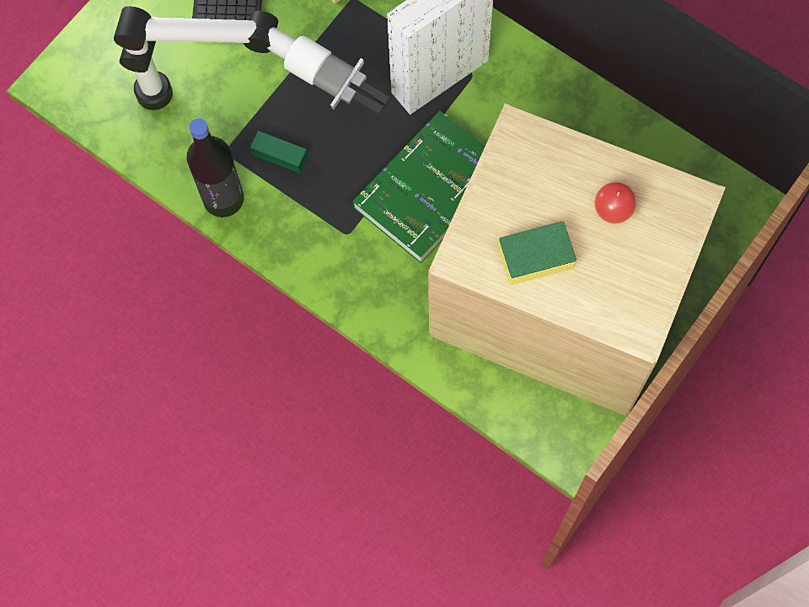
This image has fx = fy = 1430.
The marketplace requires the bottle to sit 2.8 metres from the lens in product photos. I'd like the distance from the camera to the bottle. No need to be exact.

2.4 metres

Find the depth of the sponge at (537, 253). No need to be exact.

2.2 metres

